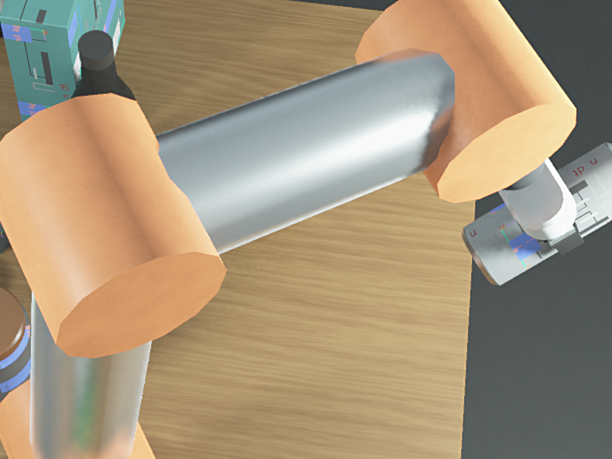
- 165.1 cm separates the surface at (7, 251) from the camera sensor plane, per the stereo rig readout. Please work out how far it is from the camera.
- 165.1 cm.
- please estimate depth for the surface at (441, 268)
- 167.7 cm.
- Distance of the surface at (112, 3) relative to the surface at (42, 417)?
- 70.4 cm.
